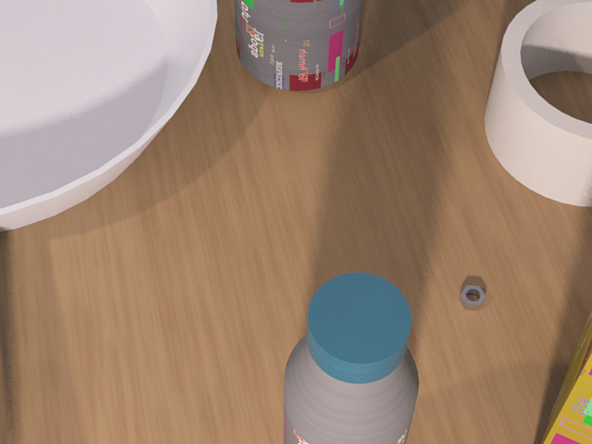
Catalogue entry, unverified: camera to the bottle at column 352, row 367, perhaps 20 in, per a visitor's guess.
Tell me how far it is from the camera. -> 11.8 in
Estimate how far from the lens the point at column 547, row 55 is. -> 20.7 in
